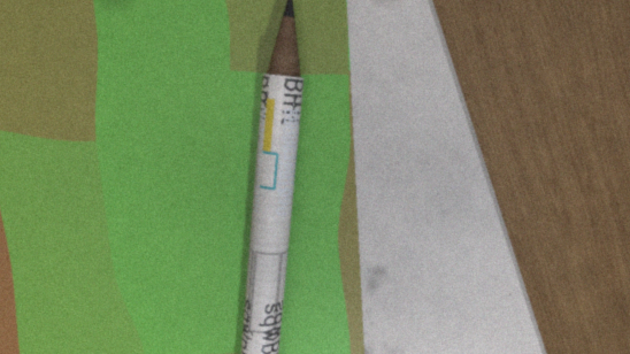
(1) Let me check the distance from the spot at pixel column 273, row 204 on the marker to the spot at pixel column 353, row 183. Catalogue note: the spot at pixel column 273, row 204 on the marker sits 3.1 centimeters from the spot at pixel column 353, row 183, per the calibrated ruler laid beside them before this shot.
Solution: 3.1 centimeters.
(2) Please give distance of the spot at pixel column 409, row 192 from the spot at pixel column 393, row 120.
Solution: 2.7 centimeters.
